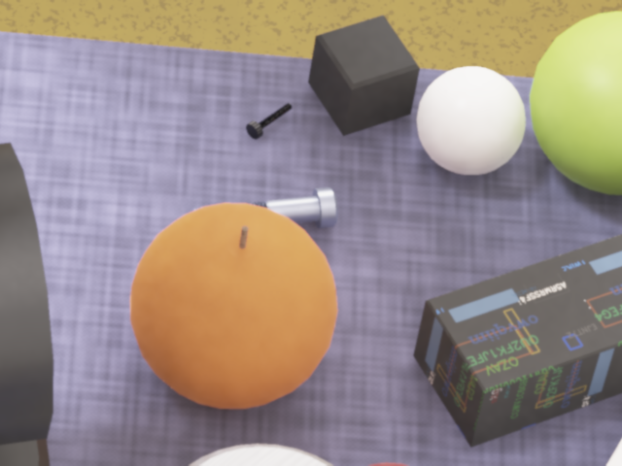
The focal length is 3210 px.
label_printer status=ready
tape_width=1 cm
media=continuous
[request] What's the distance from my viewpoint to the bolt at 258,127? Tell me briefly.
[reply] The range from the camera to the bolt at 258,127 is 126 cm.
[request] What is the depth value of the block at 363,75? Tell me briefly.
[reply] The camera sees the block at 363,75 at a depth of 125 cm.
